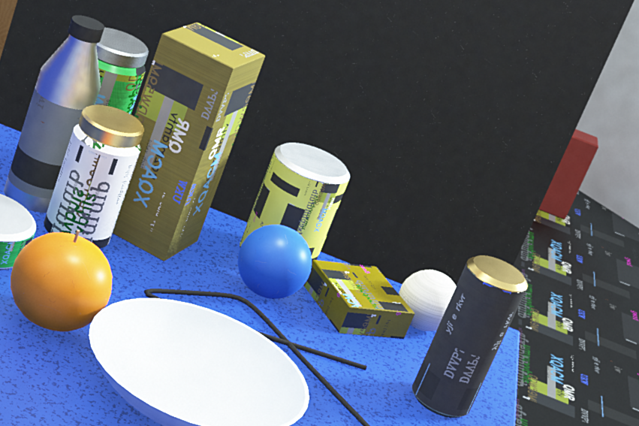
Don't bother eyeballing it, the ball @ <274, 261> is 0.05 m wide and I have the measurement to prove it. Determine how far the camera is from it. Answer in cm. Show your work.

True size ≈ 5.0 cm (given)
Opposite edges: (238, 261), (311, 261)
Size in pixels = 311 − 238 = 73 px
Focal length ≈ 1560 px
Depth = focal length × true size ÷ size in pixels = 1560 × 5.0 ÷ 73 = 106.8 cm
